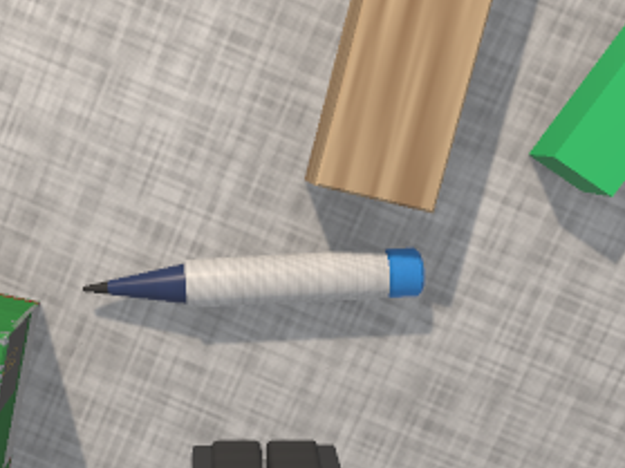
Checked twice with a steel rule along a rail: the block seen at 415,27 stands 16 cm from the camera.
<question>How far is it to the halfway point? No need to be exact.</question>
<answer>8 cm</answer>
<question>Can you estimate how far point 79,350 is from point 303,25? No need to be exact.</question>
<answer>approximately 9 cm</answer>
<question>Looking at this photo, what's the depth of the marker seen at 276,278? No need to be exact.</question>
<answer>approximately 17 cm</answer>
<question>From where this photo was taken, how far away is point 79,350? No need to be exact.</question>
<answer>approximately 18 cm</answer>
